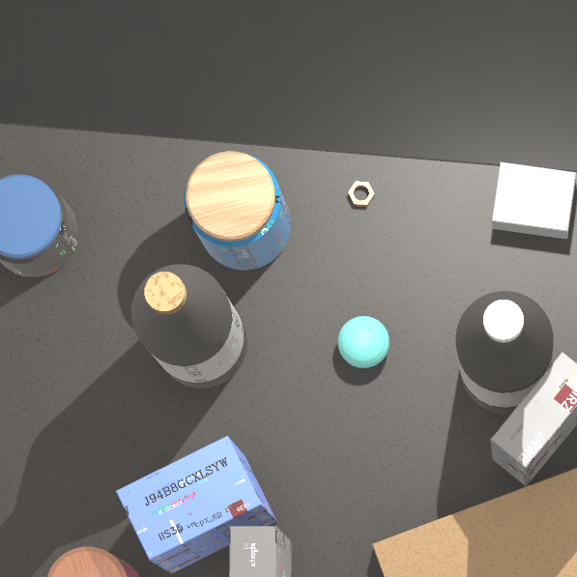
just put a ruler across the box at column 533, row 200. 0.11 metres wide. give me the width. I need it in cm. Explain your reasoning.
True size ≈ 11.0 cm (as stated)
So the width is 11.0 cm.
